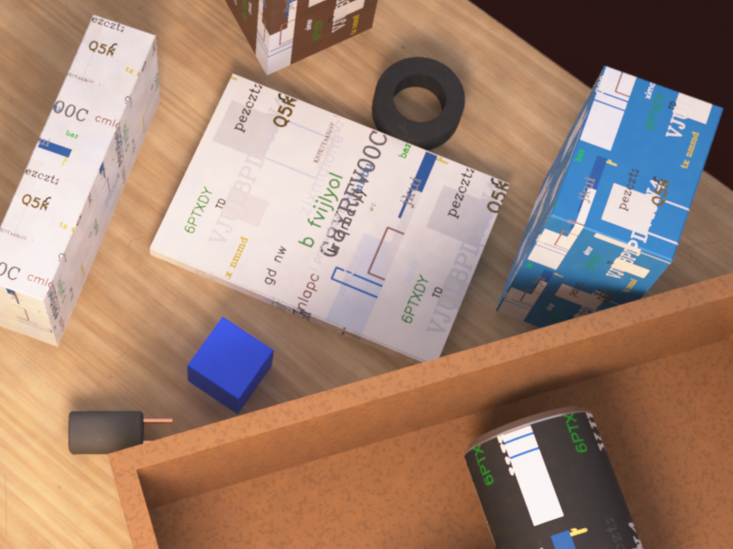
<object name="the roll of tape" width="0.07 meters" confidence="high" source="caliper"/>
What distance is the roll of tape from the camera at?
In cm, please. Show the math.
Actual size = 7.0 cm (your figure)
Endpoints: (376, 83), (460, 117)
Size in pixels = sqrt((460 - 376)^2 + (117 - 83)^2) = 91 px
Focal length ≈ 1640 px
Distance = focal length * actual size / size in pixels = 1640 * 7.0 / 91 = 126.2 cm
